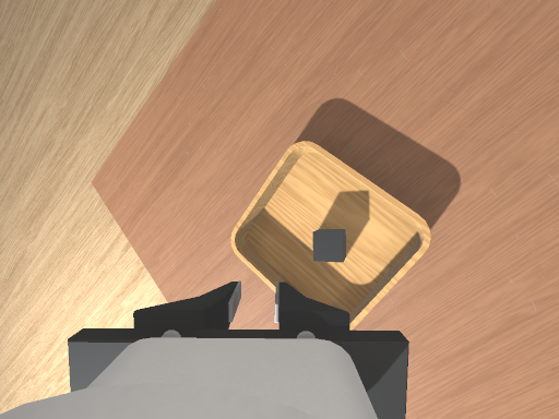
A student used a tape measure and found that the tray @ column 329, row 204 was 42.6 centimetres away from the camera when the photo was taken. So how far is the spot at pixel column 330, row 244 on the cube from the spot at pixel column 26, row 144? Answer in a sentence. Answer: The Euclidean distance from the spot at pixel column 330, row 244 on the cube to the spot at pixel column 26, row 144 measures 291.4 centimetres.
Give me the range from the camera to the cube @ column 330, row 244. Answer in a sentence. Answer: The distance between the lens and the cube @ column 330, row 244 is 38.2 centimetres.
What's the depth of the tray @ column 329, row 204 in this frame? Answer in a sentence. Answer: Relative to the camera, the tray @ column 329, row 204 sits at a depth of 42.6 centimetres.
